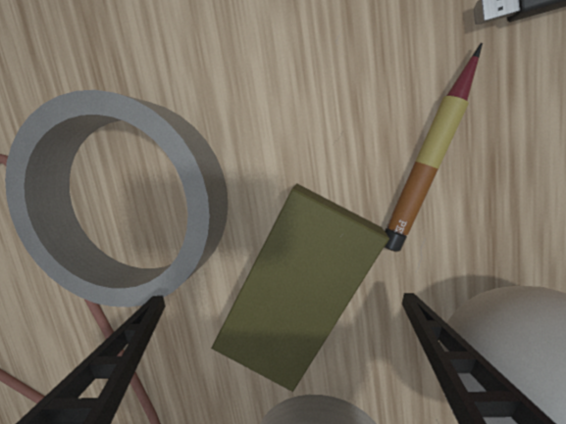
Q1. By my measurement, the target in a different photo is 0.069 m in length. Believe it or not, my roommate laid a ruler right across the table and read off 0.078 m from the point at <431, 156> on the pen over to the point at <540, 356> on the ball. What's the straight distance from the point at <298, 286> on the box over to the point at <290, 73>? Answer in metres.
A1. About 0.095 m

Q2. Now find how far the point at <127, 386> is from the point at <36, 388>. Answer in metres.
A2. About 0.161 m

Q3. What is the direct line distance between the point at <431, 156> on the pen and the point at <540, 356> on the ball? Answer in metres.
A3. 0.078 m

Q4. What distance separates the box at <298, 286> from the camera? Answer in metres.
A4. About 0.135 m

